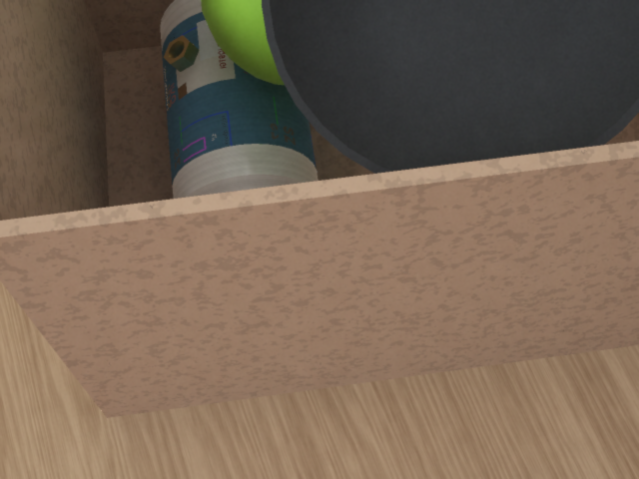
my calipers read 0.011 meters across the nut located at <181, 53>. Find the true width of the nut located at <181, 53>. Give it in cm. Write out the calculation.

True size = 1.1 cm, as given
So the width is 1.1 cm.
